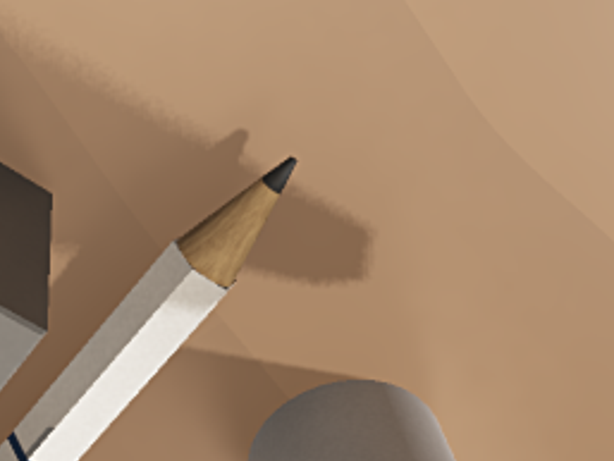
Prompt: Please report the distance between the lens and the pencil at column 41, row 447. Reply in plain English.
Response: The range from the camera to the pencil at column 41, row 447 is 0.14 m.

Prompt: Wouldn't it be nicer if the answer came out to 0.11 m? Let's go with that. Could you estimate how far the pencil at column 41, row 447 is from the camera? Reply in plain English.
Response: The pencil at column 41, row 447 sits 0.14 m from the camera.

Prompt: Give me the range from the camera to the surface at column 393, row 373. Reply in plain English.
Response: The surface at column 393, row 373 is at a depth of 0.16 m.

